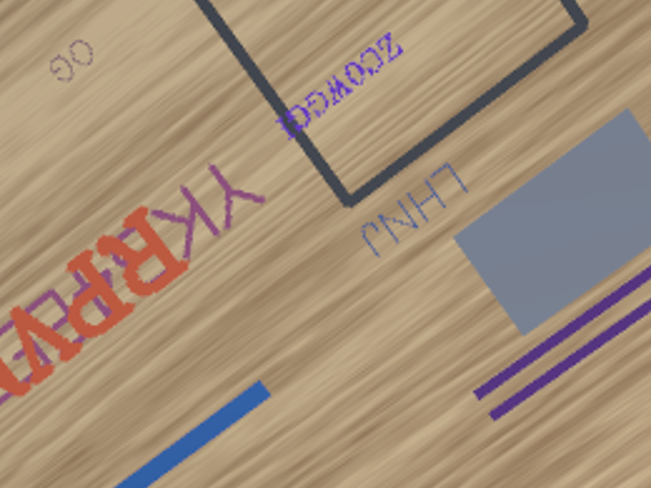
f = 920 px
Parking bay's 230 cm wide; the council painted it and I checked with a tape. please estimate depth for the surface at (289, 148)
22.8 cm.
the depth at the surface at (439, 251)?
23.5 cm.
